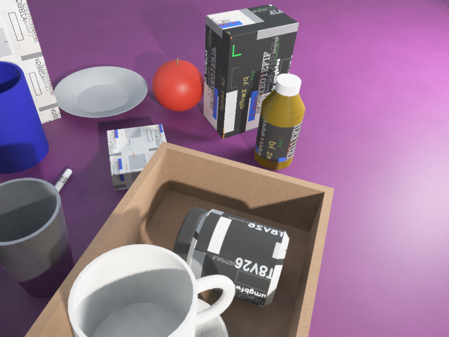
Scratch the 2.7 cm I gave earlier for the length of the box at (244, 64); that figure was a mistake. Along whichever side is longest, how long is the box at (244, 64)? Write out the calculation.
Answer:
Depth ≈ 54.7 cm
Edge pixels: (249, 130), (252, 7)
Size in the image = √((252 - 249)² + (130 - 7)²) = 123 px
Focal length ≈ 380 px
Actual size = depth × size in the image / focal length = 54.7 × 123 / 380 = 17.7 cm
